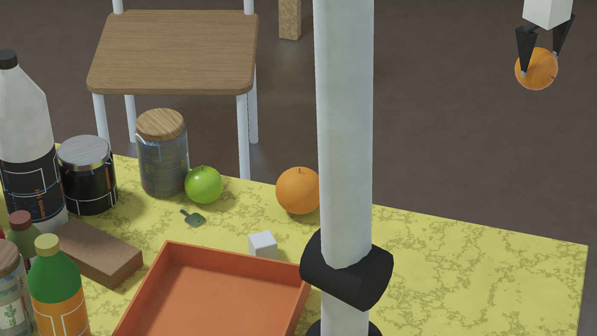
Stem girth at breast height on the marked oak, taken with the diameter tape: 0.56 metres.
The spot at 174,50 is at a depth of 2.8 metres.
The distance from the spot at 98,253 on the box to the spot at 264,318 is 0.27 metres.
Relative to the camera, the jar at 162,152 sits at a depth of 1.6 metres.
